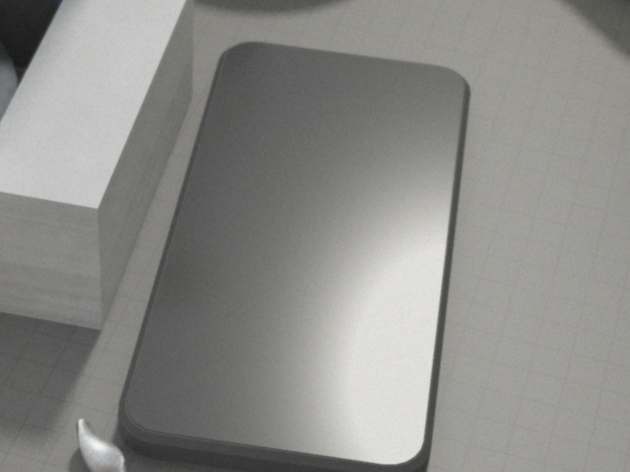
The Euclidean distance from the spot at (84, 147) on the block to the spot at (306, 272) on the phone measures 0.06 m.
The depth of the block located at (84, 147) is 0.386 m.
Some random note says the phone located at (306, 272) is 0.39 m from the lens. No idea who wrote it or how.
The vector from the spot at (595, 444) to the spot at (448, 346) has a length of 0.042 m.
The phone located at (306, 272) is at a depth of 0.404 m.
